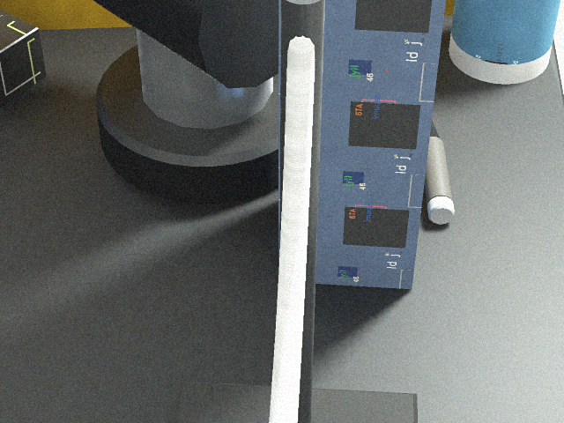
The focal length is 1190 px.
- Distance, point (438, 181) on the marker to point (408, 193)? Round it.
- 4 inches.
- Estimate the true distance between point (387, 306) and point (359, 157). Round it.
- 4 inches.
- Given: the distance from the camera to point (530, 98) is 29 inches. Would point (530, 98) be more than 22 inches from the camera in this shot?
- Yes.
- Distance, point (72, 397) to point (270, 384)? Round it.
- 4 inches.
